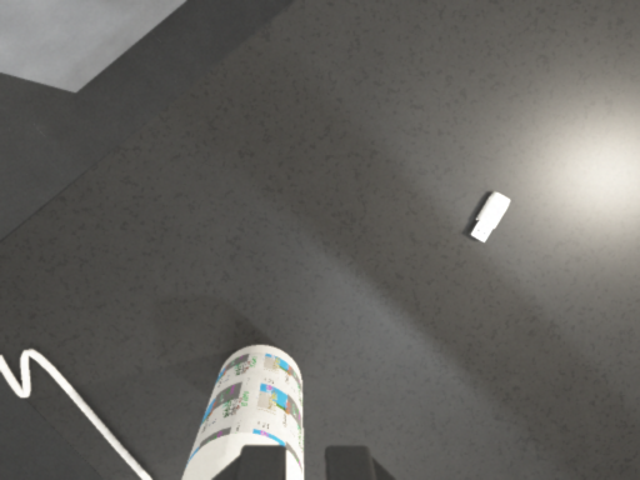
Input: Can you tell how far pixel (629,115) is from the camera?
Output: 369 mm
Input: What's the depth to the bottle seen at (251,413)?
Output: 286 mm
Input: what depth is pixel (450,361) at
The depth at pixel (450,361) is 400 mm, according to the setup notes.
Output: 400 mm
